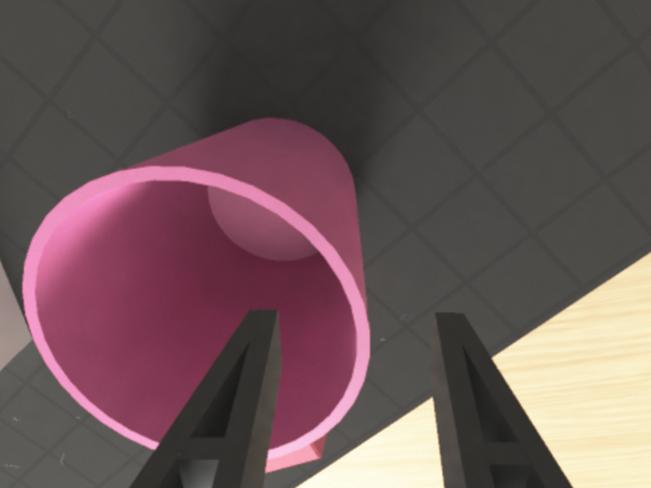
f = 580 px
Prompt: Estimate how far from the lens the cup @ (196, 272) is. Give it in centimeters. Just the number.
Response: 20.9

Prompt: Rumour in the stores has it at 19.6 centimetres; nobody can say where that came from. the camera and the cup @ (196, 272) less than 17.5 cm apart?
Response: No.

